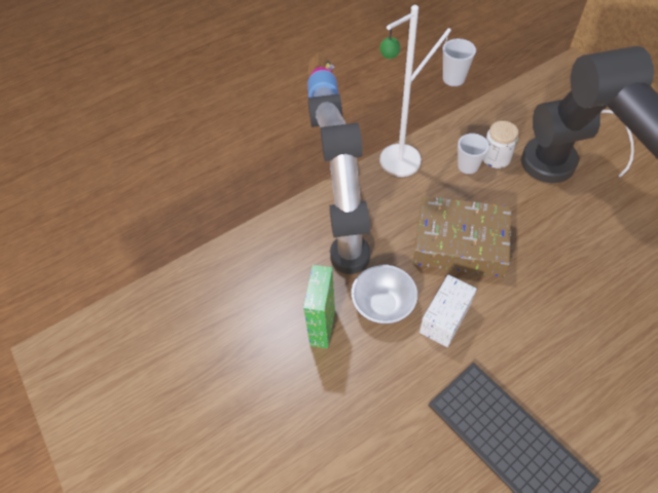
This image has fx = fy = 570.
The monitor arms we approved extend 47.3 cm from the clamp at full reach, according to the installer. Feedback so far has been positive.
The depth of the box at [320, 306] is 105.2 cm.
